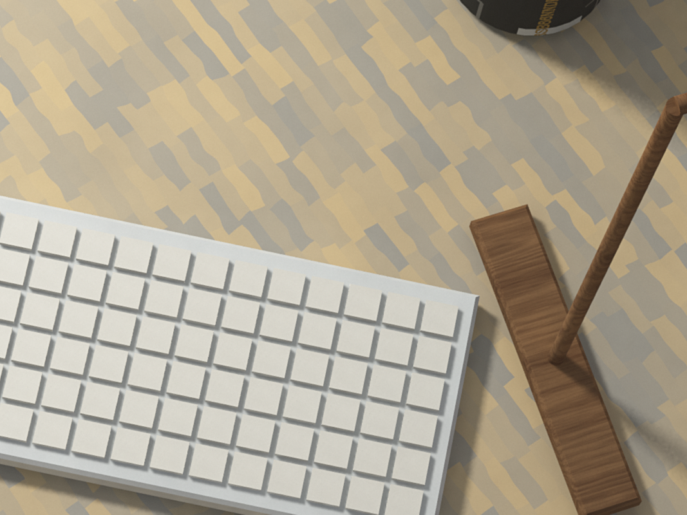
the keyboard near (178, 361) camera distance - 148 cm
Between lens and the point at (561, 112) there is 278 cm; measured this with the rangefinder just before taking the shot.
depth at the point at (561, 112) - 278 cm
